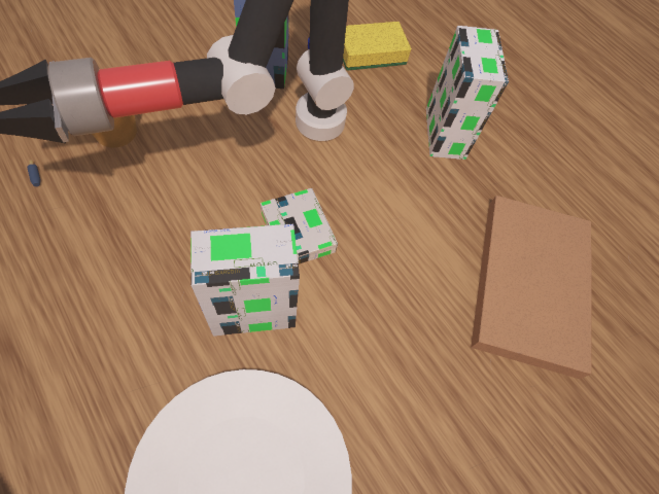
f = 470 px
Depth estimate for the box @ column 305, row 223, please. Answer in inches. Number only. 24.3
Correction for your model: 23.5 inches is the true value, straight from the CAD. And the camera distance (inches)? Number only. 23.5
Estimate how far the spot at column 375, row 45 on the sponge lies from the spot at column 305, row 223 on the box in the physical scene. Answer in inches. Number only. 13.8
